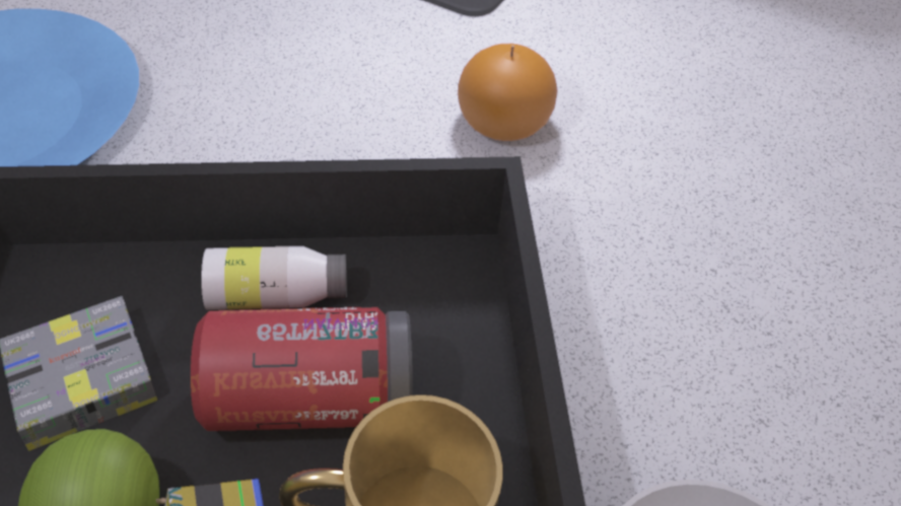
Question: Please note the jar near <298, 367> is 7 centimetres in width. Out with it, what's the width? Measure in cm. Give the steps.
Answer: Physical span = 7.0 cm (your figure)
There's nothing to calculate: the width is 7.0 cm.
